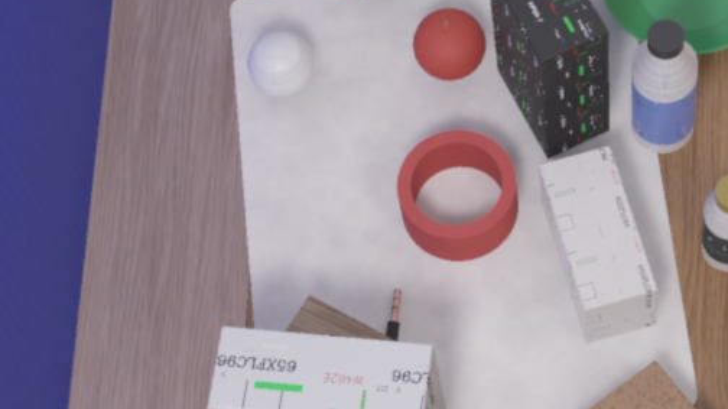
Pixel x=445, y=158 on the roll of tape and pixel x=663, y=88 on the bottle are 0.21 meters apart.
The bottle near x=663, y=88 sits 1.82 meters from the camera.
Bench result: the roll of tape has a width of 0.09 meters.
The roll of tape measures 0.09 meters across.
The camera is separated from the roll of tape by 1.75 meters.
